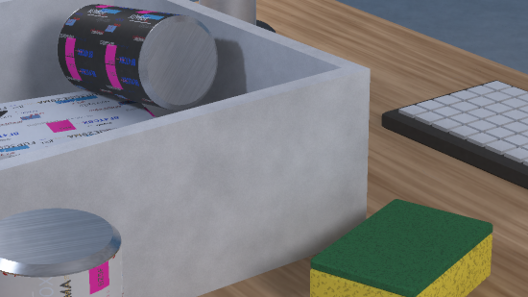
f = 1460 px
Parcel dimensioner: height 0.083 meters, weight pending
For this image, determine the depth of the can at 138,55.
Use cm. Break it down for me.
Real size ≈ 6.5 cm
Endpoints: (129, 100), (144, 9)
Size in pixels = √((144 − 129)² + (100 − 9)²) = 92 px
Distance = focal length × real size / size in pixels = 1460 × 6.5 / 92 = 103.2 cm
